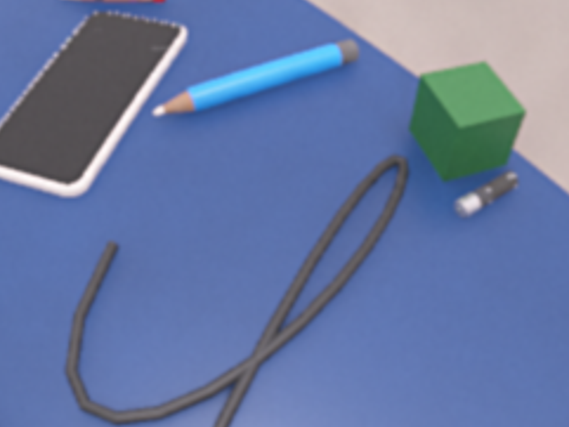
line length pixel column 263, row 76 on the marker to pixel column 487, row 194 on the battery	15.6 cm.
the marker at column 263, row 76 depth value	44.8 cm.
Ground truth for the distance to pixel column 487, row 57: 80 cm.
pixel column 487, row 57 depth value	80 cm.
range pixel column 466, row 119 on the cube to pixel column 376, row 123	7.1 cm.
